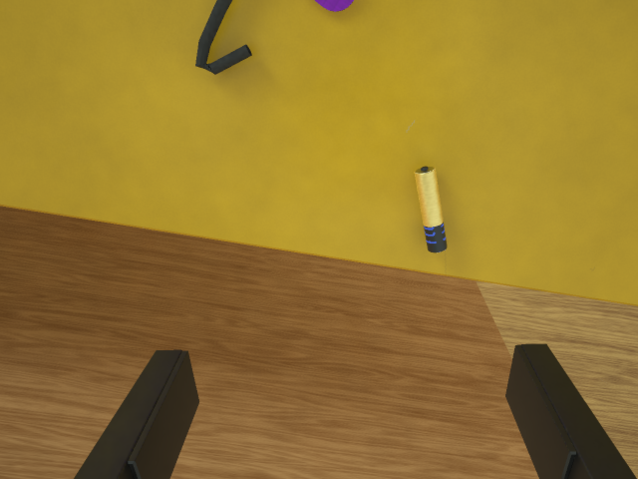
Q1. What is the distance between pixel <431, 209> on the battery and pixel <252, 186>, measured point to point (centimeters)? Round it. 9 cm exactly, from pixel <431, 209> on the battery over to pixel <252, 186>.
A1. 9

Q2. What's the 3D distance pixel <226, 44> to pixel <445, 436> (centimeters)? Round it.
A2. 46

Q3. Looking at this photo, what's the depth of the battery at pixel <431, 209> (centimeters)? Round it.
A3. 21

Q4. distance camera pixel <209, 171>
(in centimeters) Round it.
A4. 23

